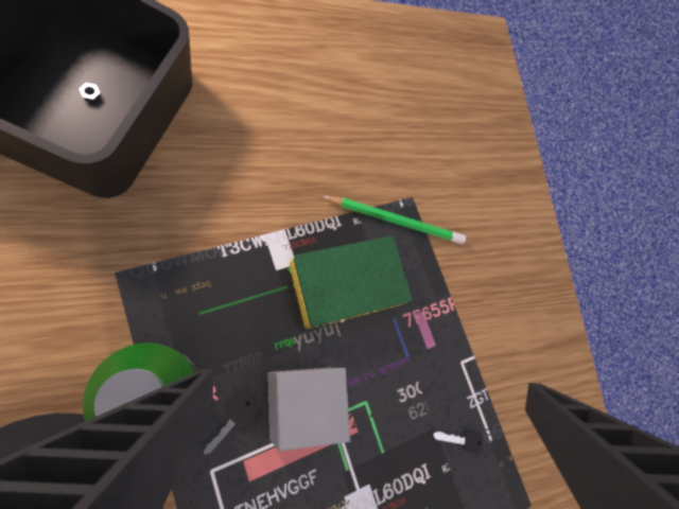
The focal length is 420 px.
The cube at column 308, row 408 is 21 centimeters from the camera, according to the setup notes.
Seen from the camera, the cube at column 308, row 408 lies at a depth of 21 centimeters.
